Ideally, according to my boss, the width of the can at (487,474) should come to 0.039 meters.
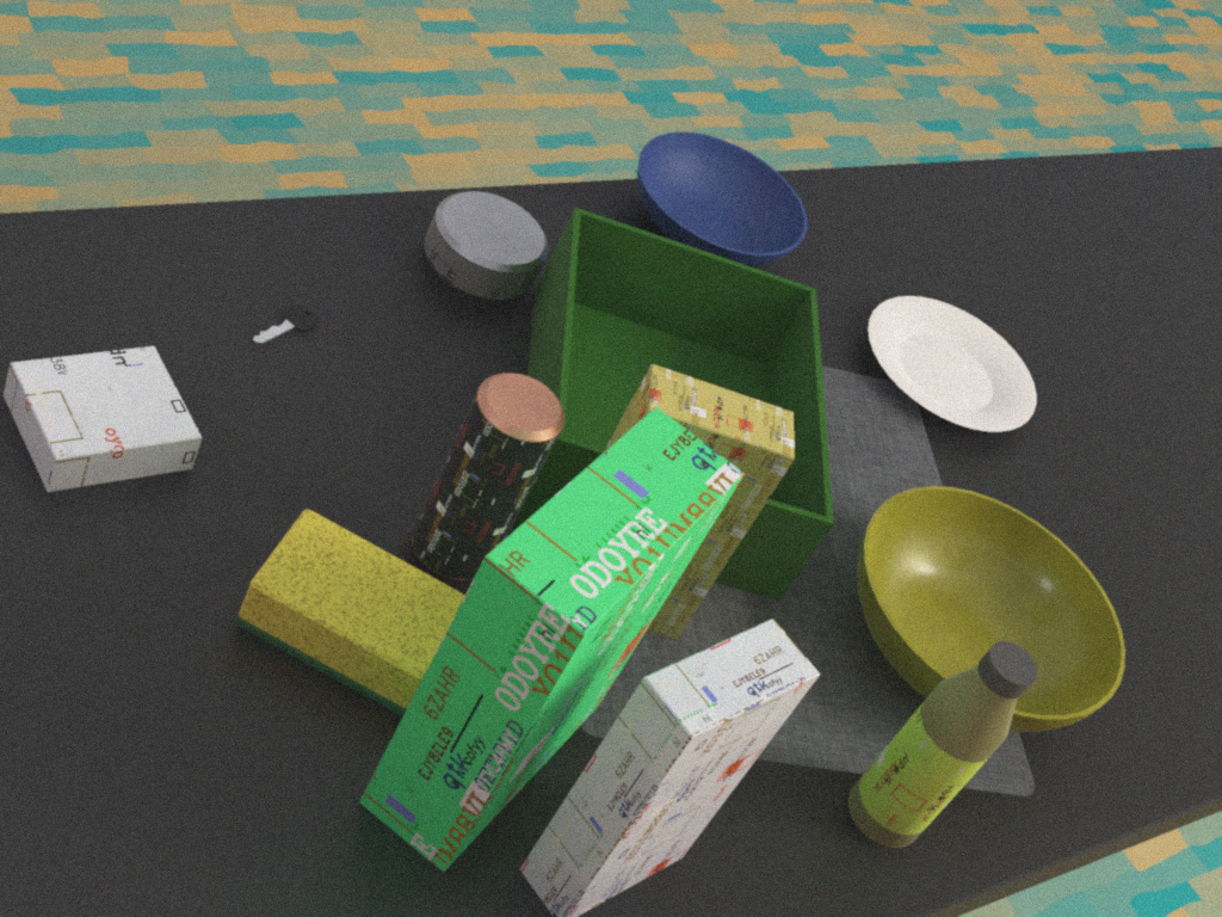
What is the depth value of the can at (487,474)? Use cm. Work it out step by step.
Actual span ≈ 5.2 cm
Endpoints: (447, 456), (527, 496)
Span in pixels = √((527 - 447)² + (496 - 456)²) = 89 px
Focal length ≈ 1840 px
Depth = focal length × actual span / span in pixels = 1840 × 5.2 / 89 = 107.5 cm
